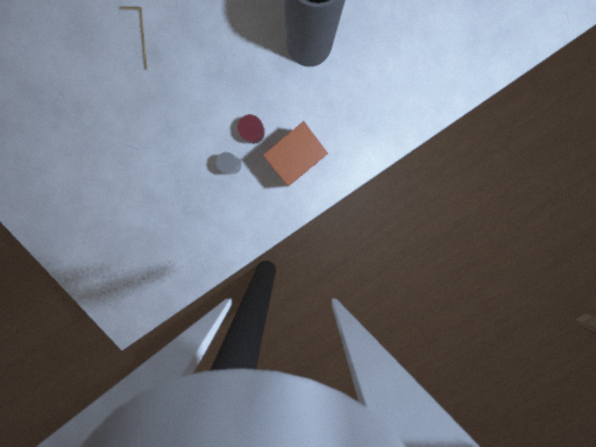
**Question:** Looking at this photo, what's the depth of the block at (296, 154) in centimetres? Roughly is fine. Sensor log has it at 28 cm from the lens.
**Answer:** 28 cm.

